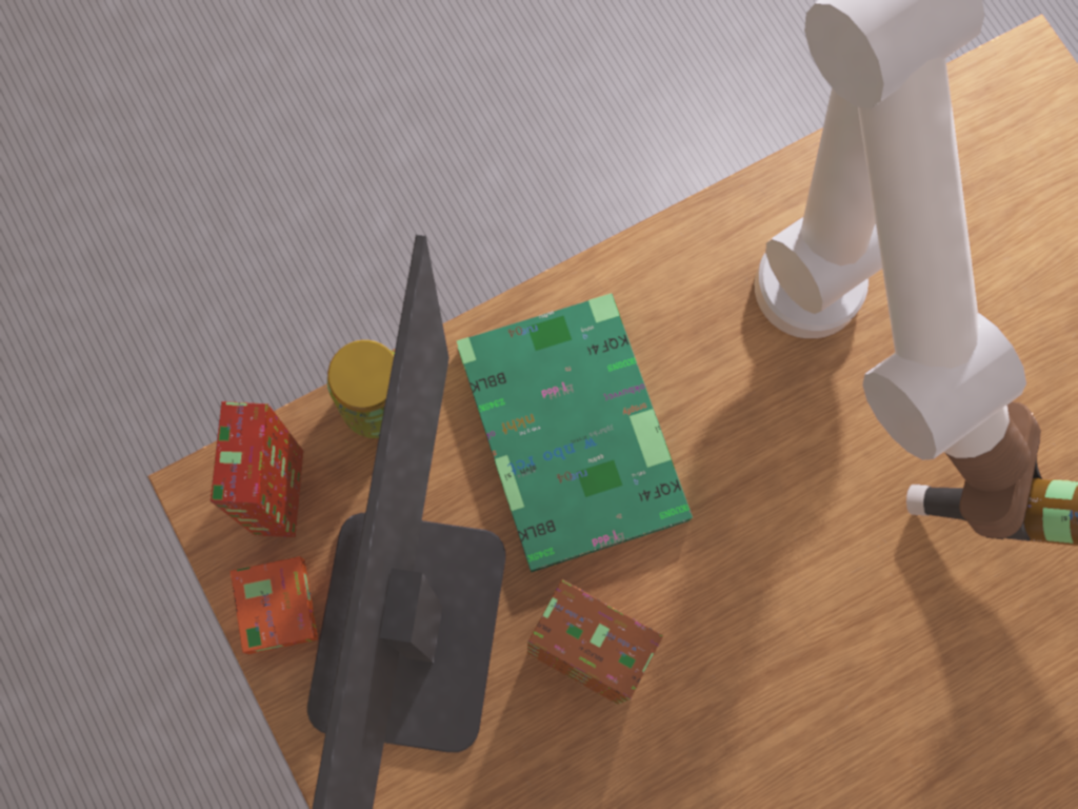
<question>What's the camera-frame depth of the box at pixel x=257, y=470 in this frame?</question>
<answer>About 1144 mm.</answer>
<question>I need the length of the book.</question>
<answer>About 250 mm.</answer>
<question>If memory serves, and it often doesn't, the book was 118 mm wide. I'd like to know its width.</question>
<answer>About 171 mm.</answer>
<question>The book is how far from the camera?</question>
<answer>About 1333 mm.</answer>
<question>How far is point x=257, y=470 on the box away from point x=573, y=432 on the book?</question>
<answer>About 340 mm.</answer>
